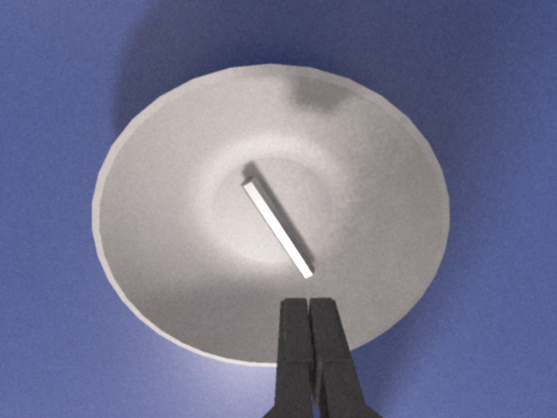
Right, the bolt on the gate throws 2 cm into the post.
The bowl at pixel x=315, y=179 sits 17.6 cm from the camera.
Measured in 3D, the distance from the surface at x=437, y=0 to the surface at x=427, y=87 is 3.5 cm.
